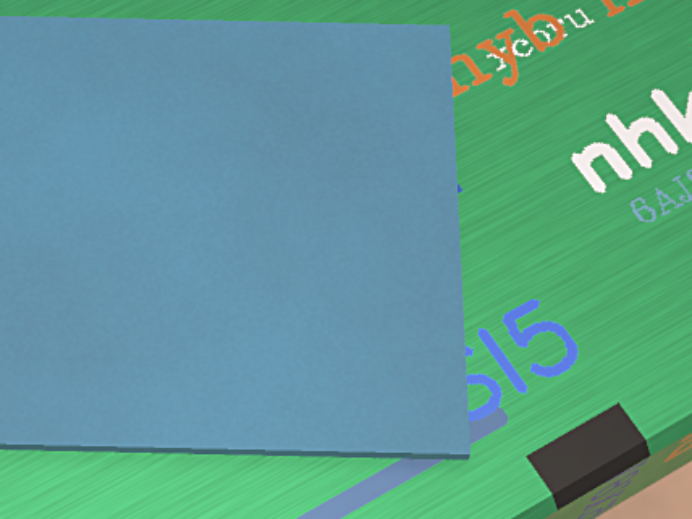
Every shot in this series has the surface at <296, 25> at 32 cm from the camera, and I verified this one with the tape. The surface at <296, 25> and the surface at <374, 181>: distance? 3.9 cm
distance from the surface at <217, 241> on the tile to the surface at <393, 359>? 4 cm
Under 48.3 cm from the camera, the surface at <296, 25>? yep
